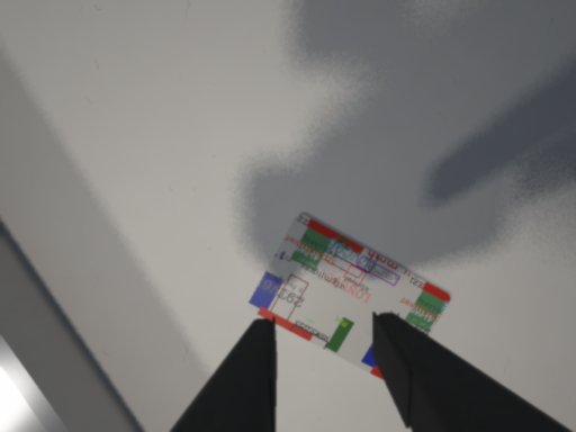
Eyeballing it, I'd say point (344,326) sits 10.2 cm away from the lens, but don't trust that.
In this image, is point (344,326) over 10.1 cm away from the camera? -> Yes
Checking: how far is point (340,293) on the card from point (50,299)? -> 14.2 cm
